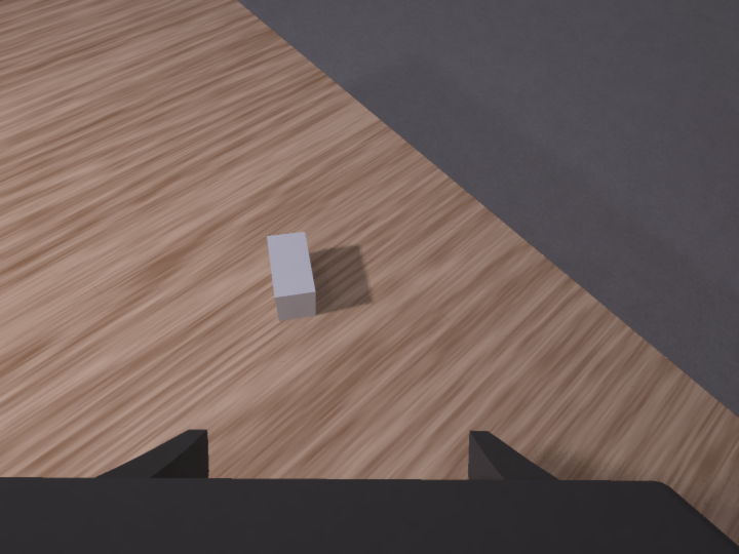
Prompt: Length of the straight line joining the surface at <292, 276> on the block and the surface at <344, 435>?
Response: Approx. 4 inches.

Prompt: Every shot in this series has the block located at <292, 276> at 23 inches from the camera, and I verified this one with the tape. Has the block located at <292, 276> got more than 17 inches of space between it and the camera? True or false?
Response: True.

